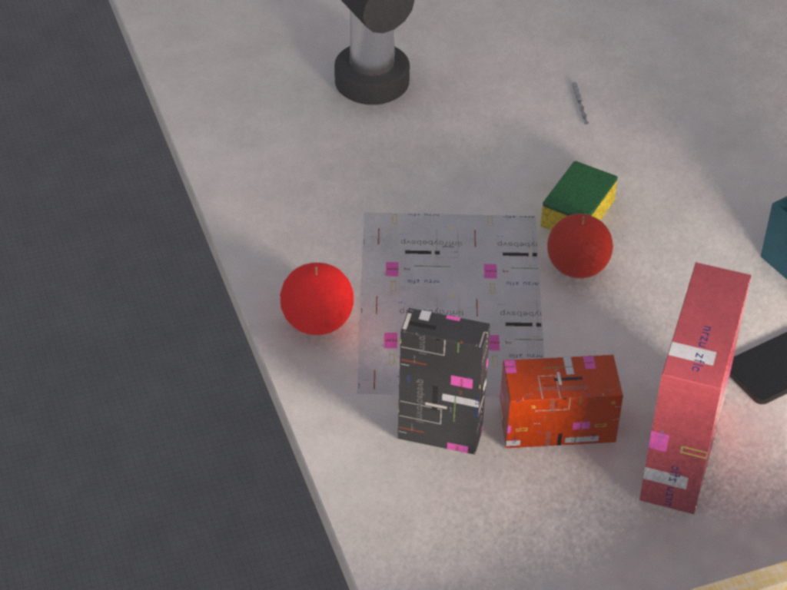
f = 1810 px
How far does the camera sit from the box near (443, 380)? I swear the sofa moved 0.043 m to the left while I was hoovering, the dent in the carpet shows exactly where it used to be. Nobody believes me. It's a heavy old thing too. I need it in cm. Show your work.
Actual span ≈ 9.1 cm
Edge pixels: (399, 378), (485, 384)
Span in the image = √((485 − 399)² + (384 − 378)²) = 86 px
Depth = focal length × actual span ÷ span in the image = 1810 × 9.1 ÷ 86 = 191.5 cm
